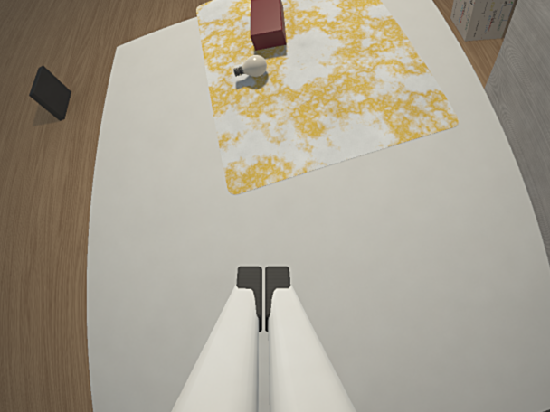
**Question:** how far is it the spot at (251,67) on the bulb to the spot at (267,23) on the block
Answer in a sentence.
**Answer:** It comes to 7.4cm.

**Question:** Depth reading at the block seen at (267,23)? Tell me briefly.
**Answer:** Approximately 41.2cm.

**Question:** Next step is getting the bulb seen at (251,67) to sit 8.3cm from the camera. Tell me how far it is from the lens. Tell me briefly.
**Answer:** 39.7cm or so.

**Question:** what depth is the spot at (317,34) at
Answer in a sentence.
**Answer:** The depth is 42.4cm.

